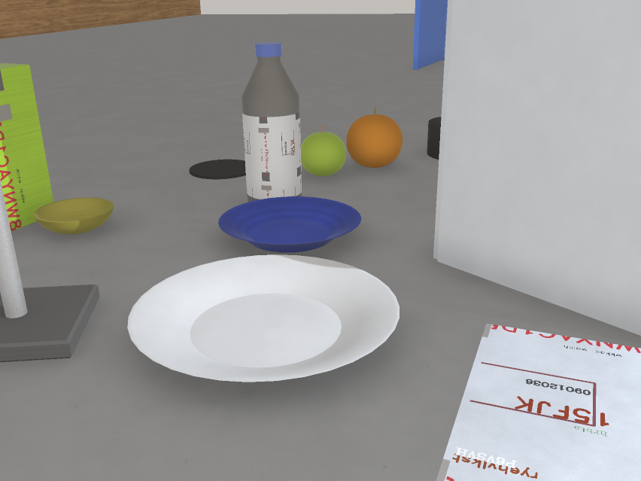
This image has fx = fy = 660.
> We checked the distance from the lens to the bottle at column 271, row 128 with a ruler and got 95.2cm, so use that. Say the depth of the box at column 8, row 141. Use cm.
approx. 91cm
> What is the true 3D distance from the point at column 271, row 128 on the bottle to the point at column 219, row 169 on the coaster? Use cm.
approx. 28.3cm
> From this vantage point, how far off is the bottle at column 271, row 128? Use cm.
95.2cm
